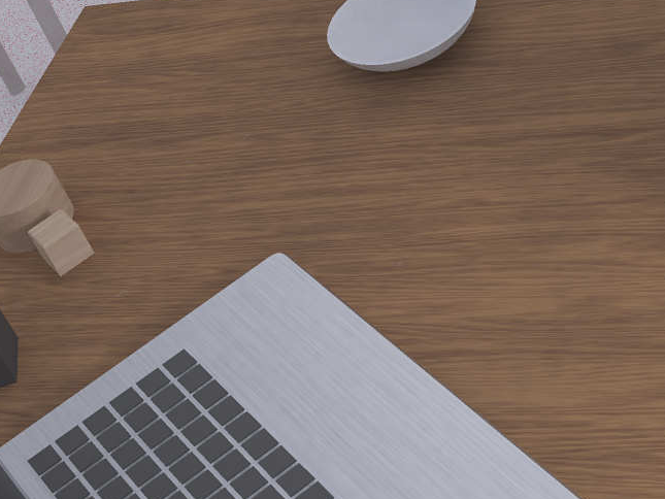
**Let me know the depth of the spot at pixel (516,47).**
115.7 cm.

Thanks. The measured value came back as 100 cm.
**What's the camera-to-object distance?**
It's 100 cm away.

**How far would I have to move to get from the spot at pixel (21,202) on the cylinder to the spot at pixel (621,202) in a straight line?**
I get 34.4 cm.

